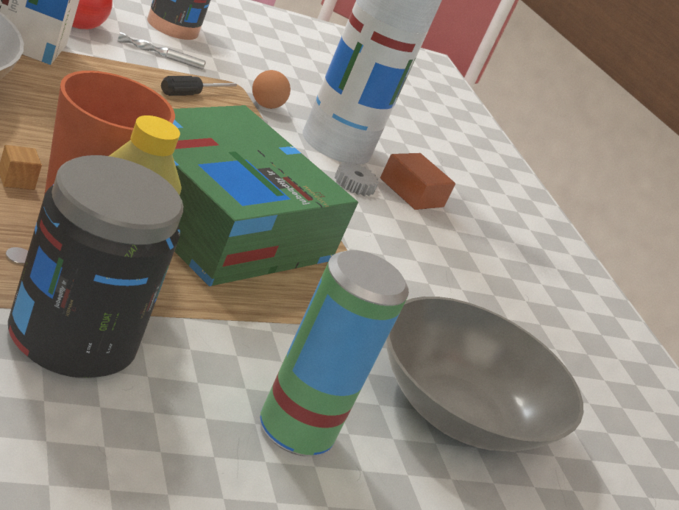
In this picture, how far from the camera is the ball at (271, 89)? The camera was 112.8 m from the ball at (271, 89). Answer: About 112.8 centimetres, going by the photo. Is 112.8 m a typo?
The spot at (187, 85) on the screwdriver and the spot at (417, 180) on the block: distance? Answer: I get 24.6 centimetres.
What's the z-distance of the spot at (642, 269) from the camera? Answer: Around 343.1 centimetres.
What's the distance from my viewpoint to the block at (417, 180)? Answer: I'd say 108 centimetres.
